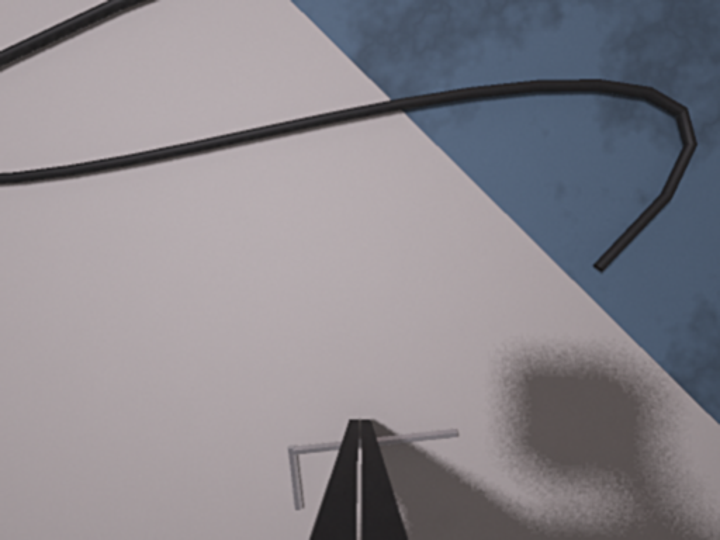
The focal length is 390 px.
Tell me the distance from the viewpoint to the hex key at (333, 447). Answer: The camera is 0.133 m from the hex key at (333, 447).
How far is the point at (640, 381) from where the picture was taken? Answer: Estimated at 0.134 m.
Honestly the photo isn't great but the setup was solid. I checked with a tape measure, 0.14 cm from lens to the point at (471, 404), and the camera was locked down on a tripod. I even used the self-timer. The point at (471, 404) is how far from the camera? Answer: It looks closer to 0.135 m, so I'd double-check that 0.14 cm.
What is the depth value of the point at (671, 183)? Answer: The camera is 0.129 m from the point at (671, 183).
